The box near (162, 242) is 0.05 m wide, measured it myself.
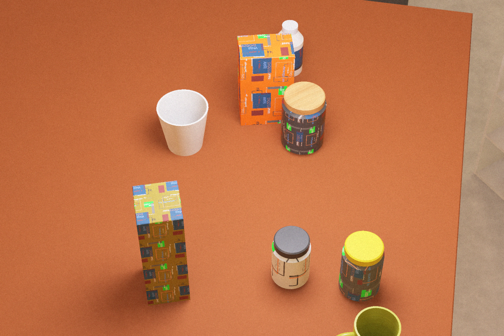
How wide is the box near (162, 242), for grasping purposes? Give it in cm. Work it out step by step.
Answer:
Actual size ≈ 5.0 cm (as stated)
There's nothing to calculate: the width is 5.0 cm.
